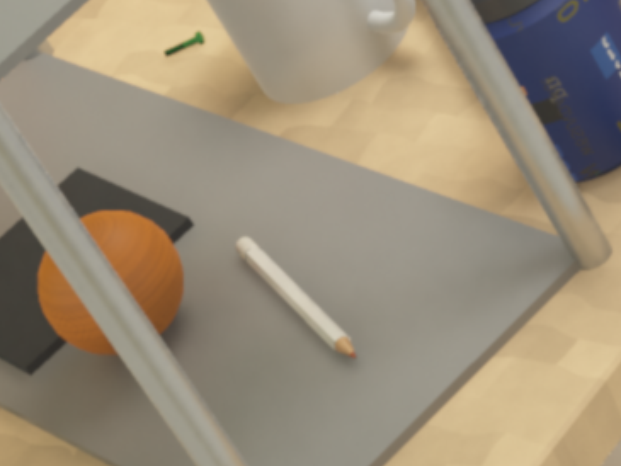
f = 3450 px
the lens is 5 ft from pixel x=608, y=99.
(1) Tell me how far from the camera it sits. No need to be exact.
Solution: 5 ft
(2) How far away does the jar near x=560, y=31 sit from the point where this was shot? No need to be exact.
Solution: 5 ft
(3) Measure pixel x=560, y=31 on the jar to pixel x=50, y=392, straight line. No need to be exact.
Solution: 1 ft
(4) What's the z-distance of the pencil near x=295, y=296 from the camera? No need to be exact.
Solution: 5 ft
